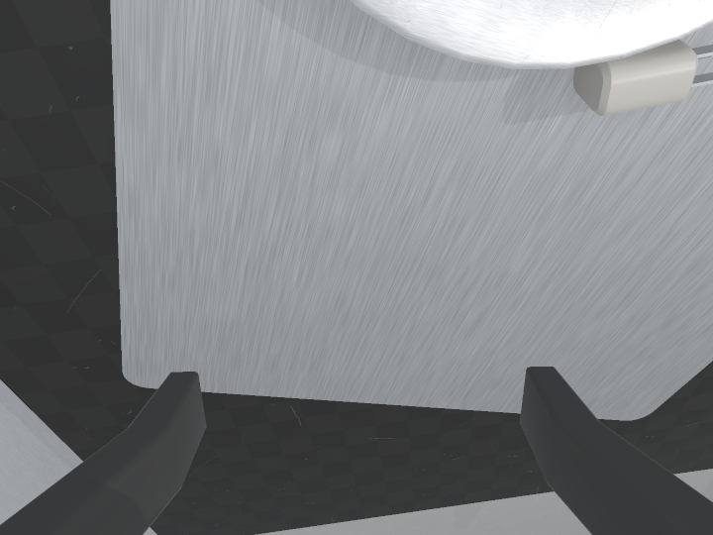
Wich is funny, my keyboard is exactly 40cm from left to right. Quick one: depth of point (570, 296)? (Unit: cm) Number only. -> 34.6
